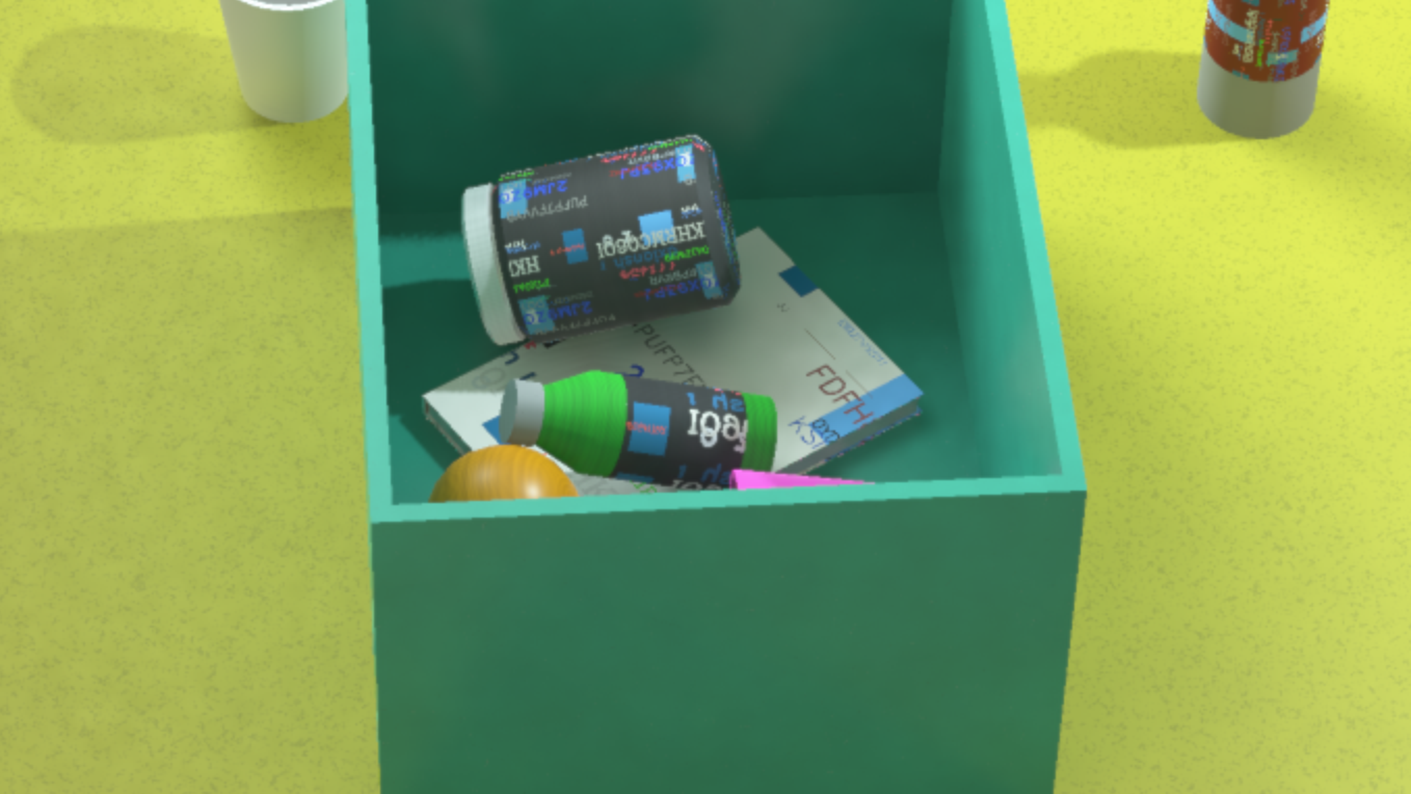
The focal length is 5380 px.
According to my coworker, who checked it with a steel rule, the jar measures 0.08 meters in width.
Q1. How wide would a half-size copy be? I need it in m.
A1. 0.04 meters.

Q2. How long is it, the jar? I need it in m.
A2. 0.12 meters.

